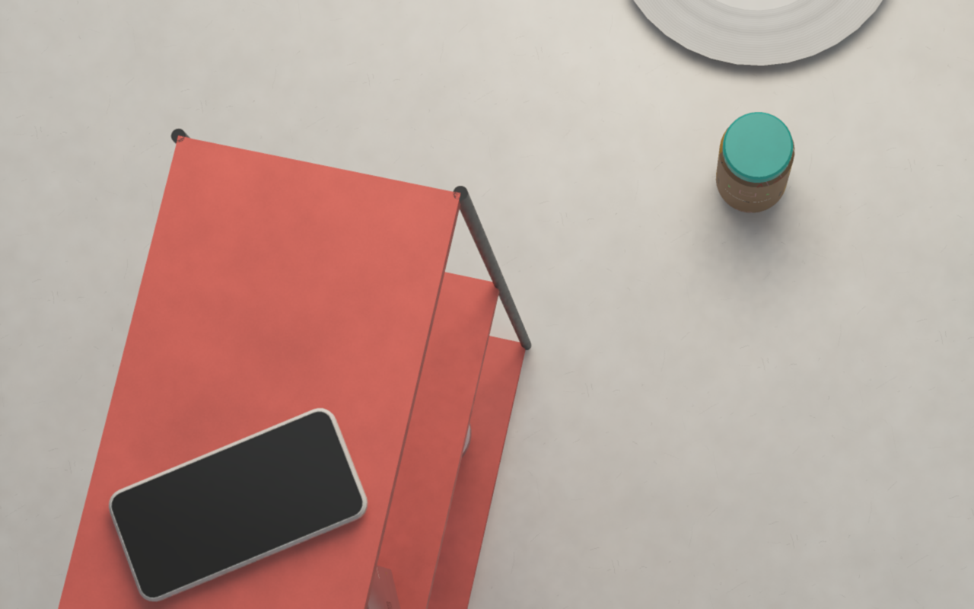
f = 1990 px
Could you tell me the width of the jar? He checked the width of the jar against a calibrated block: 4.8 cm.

4.8 cm

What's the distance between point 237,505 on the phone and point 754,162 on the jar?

51.8 cm

